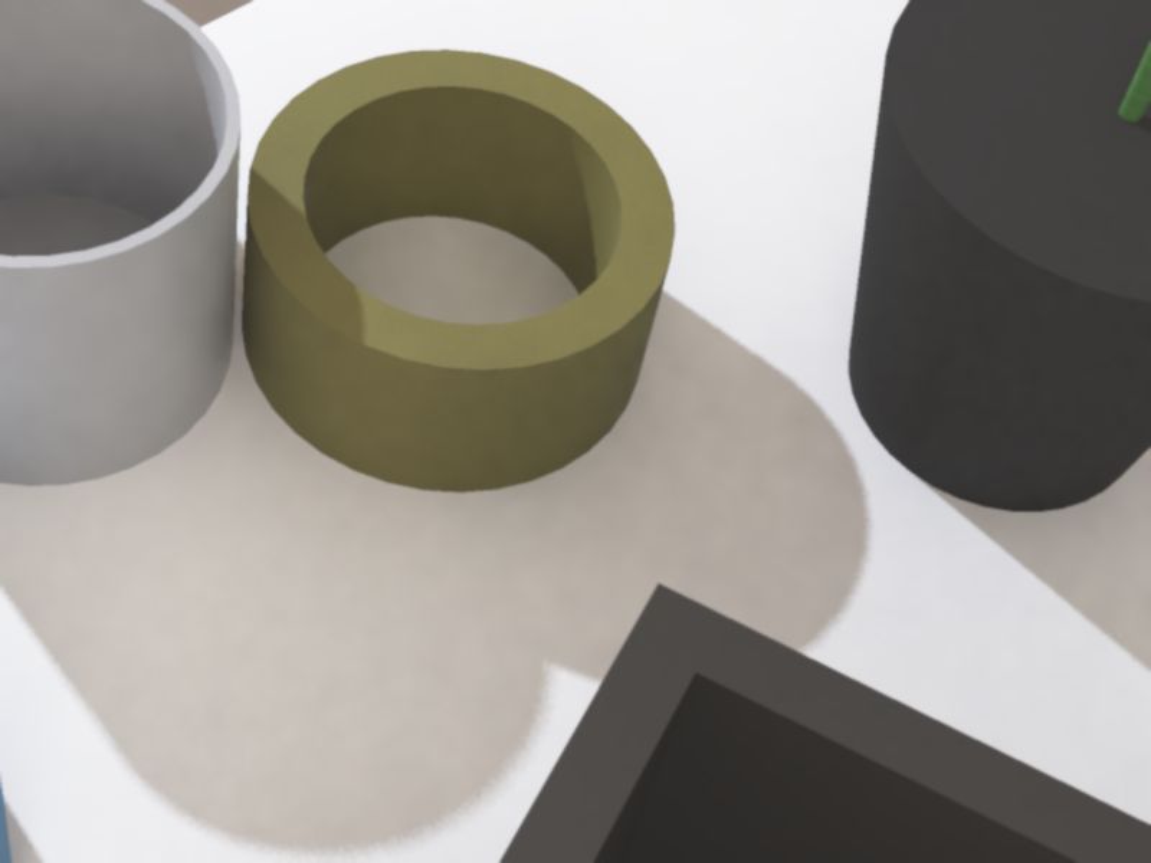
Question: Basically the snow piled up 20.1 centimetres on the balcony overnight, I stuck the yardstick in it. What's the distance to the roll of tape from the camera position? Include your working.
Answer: Physical size ≈ 9.8 cm
Edges: (244, 253), (662, 288)
Size in pixels = sqrt((662 - 244)^2 + (288 - 253)^2) = 419 px
Focal length ≈ 2220 px
Depth = focal length * physical size / size in pixels = 2220 * 9.8 / 419 = 51.9 cm
